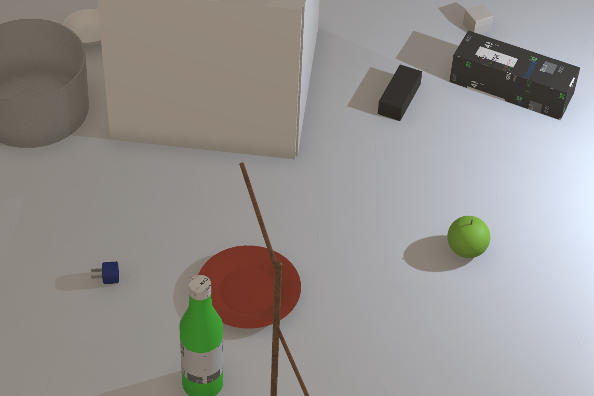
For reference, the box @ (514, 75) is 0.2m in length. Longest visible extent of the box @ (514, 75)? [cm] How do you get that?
Actual size = 20.0 cm (your figure)
No estimate is needed, so the answer is 20.0 cm.
